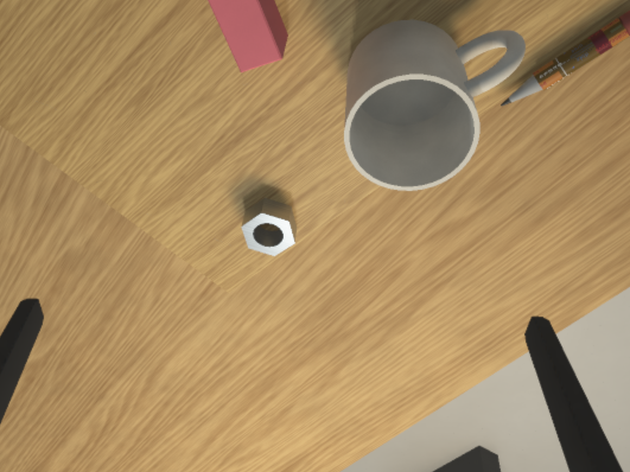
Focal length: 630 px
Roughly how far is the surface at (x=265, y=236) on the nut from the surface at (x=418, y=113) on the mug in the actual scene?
0.159 m

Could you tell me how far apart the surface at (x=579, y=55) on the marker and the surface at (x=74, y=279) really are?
0.451 m

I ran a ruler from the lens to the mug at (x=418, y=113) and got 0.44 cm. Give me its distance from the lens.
0.44 cm can't be right. It looks like about 0.439 m.

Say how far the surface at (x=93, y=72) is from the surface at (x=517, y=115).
0.298 m

